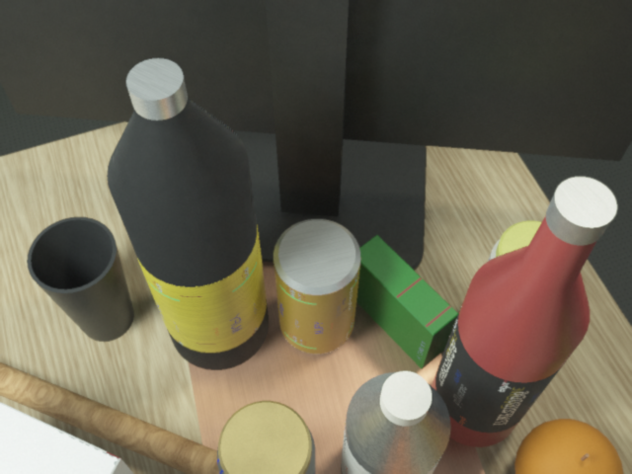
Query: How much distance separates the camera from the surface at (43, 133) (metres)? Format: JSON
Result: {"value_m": 1.557}
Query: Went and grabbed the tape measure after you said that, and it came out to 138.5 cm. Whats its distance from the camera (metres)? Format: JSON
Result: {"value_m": 1.385}
